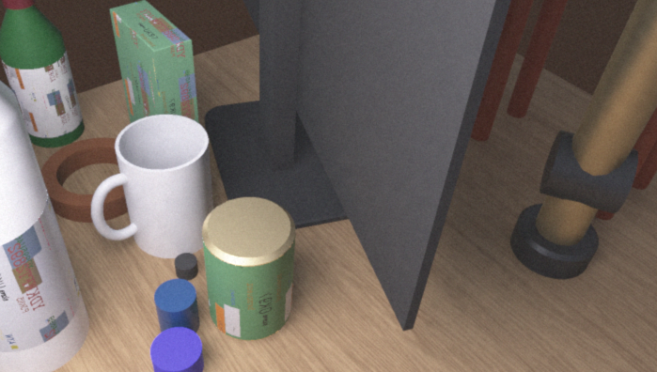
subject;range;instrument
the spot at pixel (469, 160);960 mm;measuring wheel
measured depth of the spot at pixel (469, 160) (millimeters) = 960
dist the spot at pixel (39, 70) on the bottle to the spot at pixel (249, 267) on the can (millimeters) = 447
